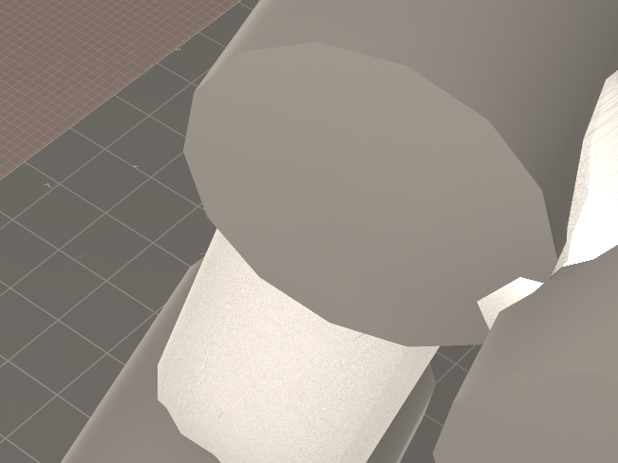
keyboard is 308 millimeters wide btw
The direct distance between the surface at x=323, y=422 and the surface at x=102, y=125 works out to 441 millimeters.
